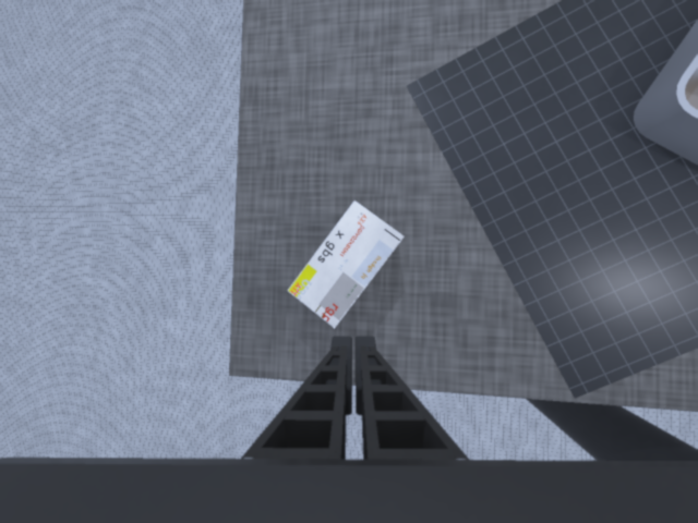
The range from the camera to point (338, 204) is 28 centimetres.
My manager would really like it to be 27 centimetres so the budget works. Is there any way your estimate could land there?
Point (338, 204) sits 28 centimetres from the camera.
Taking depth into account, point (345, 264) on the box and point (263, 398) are 128 centimetres apart.
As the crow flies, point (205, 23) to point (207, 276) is 133 centimetres.
